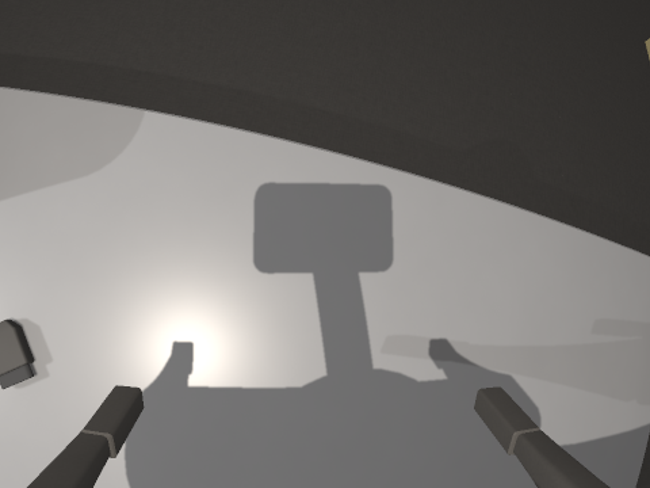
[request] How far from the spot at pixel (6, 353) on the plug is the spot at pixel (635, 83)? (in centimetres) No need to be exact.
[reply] 248 cm
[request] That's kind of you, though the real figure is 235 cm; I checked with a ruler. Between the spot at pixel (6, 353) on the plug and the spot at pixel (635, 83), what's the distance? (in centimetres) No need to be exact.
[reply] 235 cm
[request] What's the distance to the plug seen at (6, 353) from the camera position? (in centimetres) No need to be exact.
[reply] 16 cm
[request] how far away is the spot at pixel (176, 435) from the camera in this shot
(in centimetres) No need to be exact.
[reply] 19 cm
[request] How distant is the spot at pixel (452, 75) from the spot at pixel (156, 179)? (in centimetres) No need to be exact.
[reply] 134 cm
